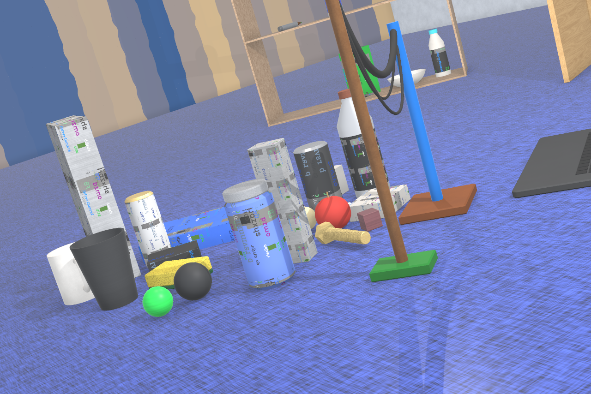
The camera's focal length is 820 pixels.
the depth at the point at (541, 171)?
131.4cm
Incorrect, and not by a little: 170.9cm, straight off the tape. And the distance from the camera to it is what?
170.9cm
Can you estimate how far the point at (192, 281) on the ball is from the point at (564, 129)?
108.2cm
